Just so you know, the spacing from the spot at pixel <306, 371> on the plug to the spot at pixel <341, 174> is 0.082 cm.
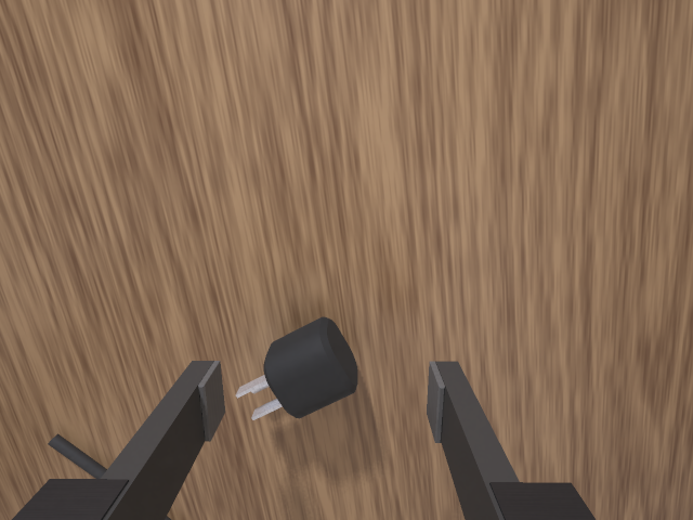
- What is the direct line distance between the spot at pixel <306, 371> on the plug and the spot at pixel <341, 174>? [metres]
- That 0.082 cm doesn't fit this picture. I'd estimate 0.082 m.
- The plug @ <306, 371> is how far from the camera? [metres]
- 0.152 m
